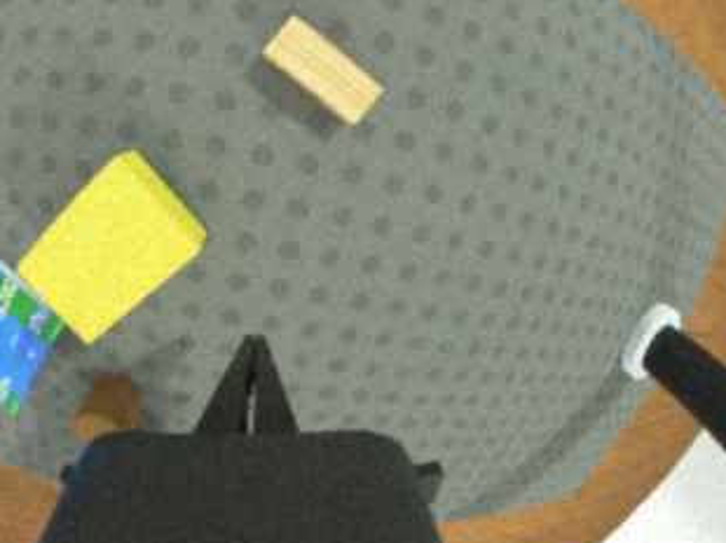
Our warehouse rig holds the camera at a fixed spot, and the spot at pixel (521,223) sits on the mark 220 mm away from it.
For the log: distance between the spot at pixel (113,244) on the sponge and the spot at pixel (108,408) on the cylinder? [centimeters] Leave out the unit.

9.9

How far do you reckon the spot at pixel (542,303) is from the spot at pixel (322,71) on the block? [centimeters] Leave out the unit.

20

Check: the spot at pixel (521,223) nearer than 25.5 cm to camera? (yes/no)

yes

